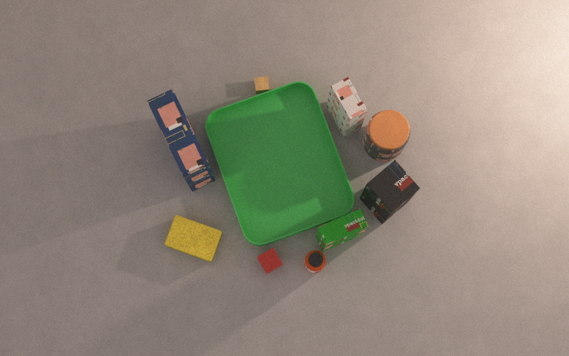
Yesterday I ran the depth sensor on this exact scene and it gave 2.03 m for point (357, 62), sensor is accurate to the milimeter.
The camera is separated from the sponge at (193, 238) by 1.94 m.
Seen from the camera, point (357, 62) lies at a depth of 2.03 m.
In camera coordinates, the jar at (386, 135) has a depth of 1.89 m.
